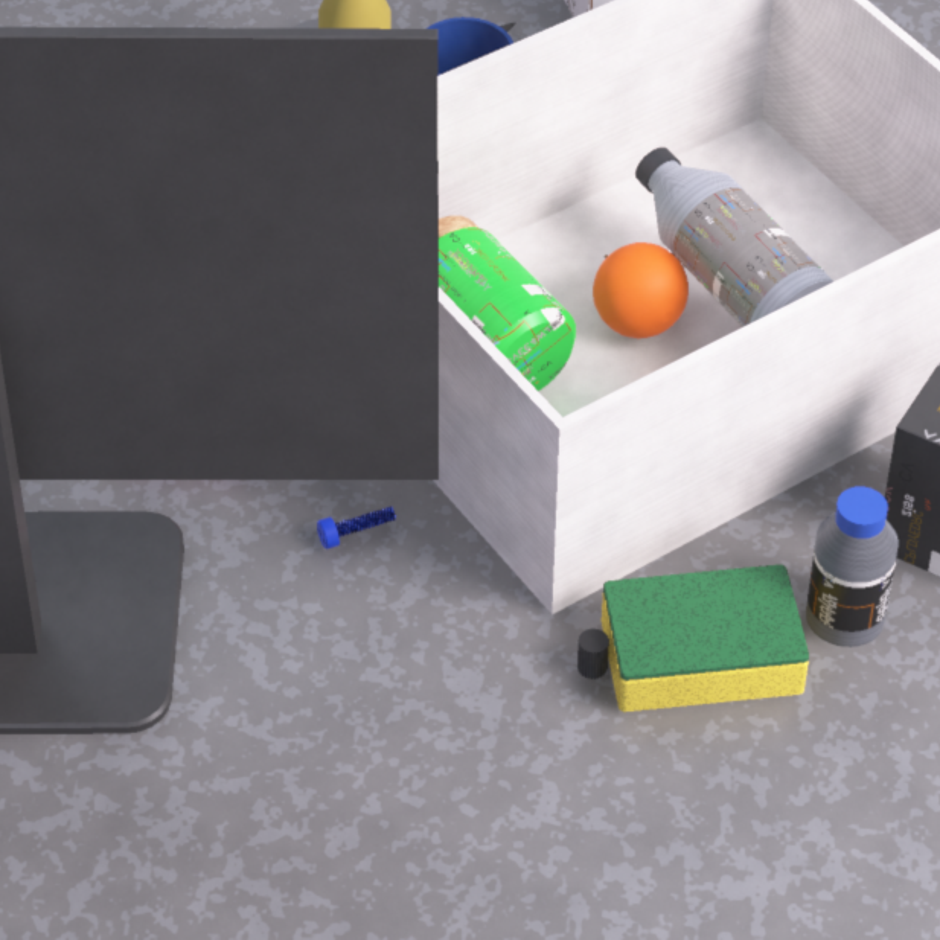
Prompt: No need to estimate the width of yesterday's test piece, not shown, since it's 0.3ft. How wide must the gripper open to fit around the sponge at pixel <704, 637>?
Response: 0.3ft

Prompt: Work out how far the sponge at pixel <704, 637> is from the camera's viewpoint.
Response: 5.8ft

